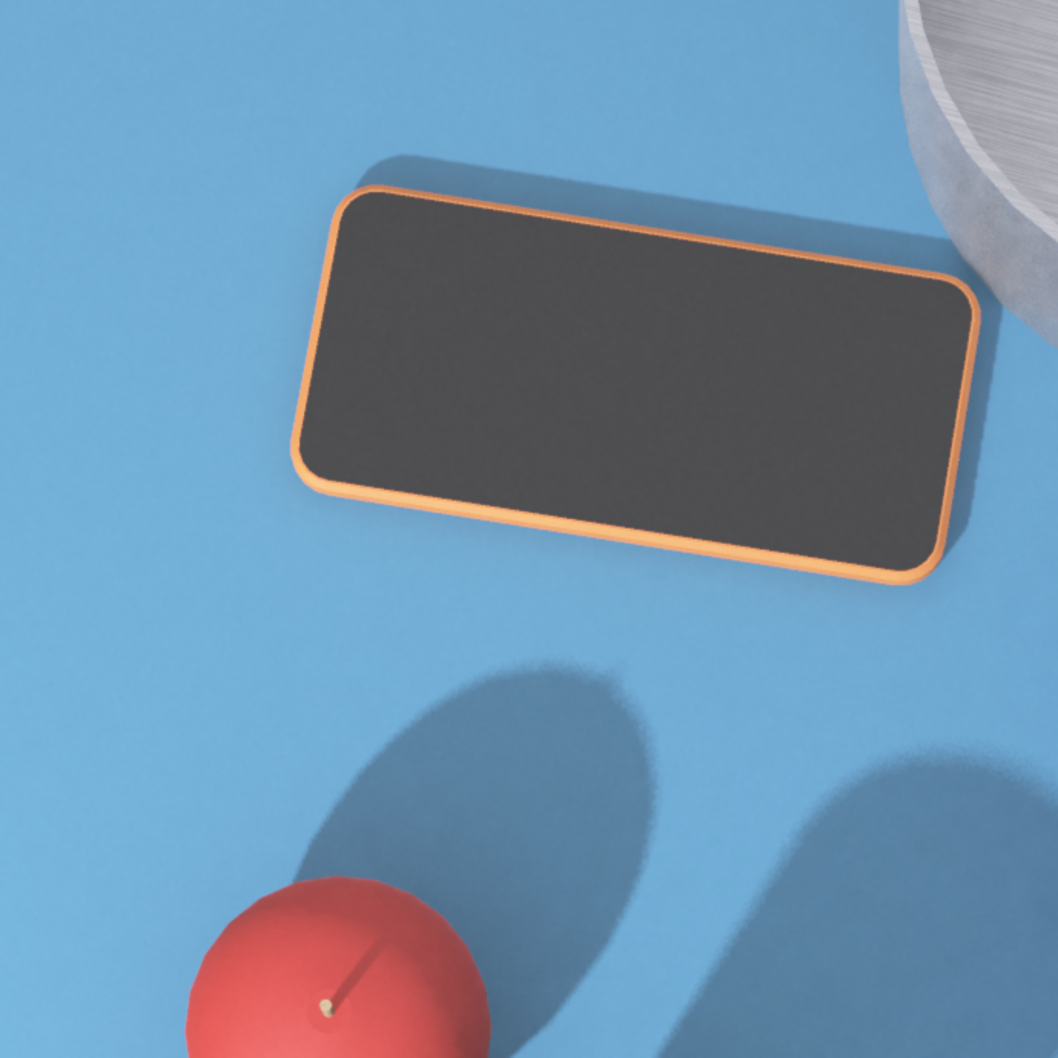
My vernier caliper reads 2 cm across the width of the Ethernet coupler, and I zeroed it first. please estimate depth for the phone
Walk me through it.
True span ~ 7.3 cm
Edges: (610, 540), (660, 229)
Span in the image = sqrt((660 - 610)**2 + (540 - 229)**2) = 315 px
Focal length ~ 5900 px
Distance from the camera = focal length * true span / span in the image = 5900 * 7.3 / 315 = 136.7 cm
